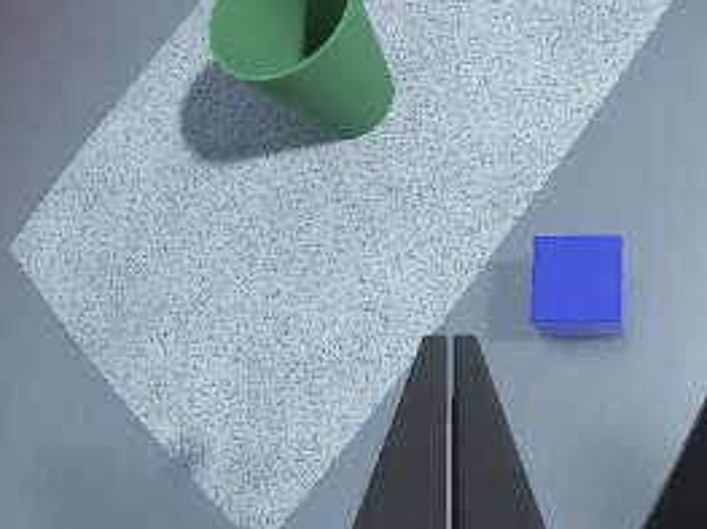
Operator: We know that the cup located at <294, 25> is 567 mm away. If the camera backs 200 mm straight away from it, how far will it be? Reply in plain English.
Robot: That comes to 767 mm.
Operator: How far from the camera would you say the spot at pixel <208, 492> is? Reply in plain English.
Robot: 561 mm.
